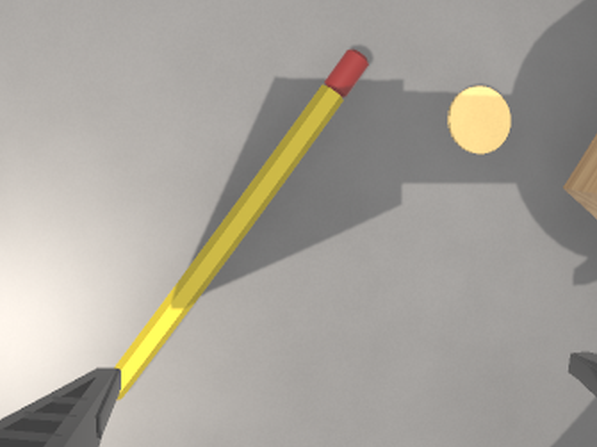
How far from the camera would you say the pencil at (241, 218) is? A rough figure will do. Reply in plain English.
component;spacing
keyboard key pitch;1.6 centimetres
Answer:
About 17 centimetres from the camera.
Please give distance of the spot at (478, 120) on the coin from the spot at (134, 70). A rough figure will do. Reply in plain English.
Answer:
Estimated: 9 centimetres.
